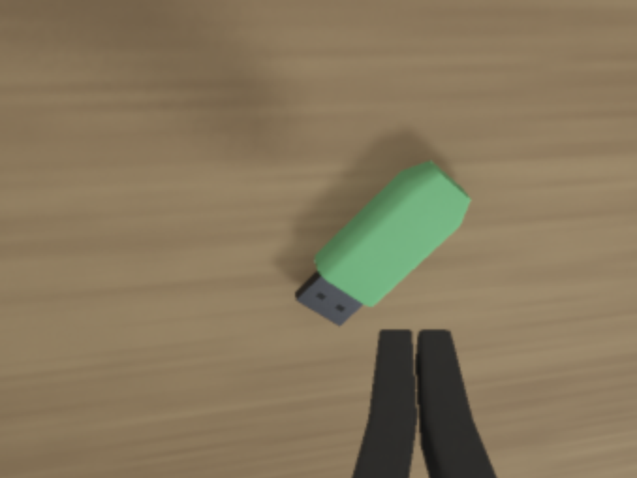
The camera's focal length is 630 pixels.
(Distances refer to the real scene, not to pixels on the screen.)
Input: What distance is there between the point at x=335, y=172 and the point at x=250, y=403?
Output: Around 7 centimetres
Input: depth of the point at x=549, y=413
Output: Around 19.7 centimetres
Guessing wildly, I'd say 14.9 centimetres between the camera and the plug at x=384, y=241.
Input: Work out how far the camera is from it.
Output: Around 13.7 centimetres
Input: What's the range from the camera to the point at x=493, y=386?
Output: Around 18.5 centimetres
